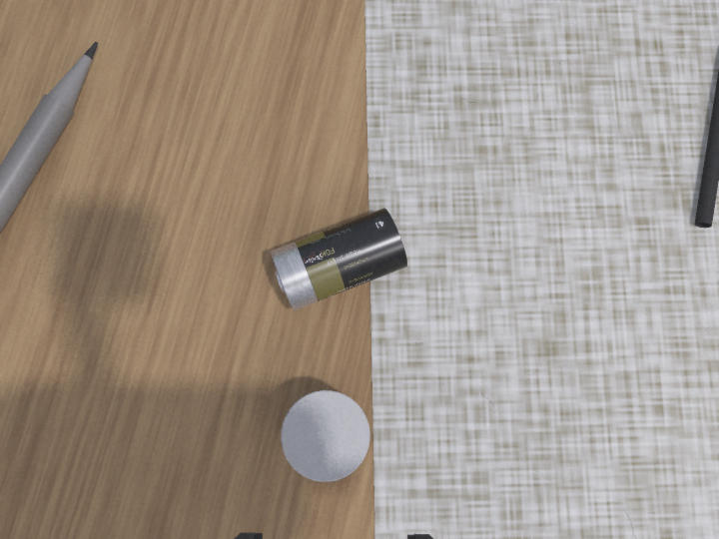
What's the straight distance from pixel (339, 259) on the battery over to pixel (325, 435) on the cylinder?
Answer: approx. 6.7 cm
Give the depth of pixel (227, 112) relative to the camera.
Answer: approx. 31.1 cm
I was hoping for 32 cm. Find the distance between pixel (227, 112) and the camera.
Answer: approx. 31.1 cm
